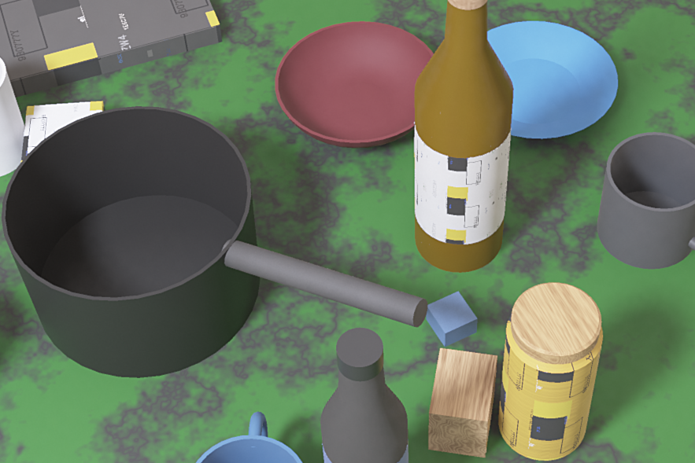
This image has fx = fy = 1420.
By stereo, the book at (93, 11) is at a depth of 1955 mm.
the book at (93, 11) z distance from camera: 1955 mm.
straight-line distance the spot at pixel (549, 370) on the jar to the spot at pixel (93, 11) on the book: 899 mm.
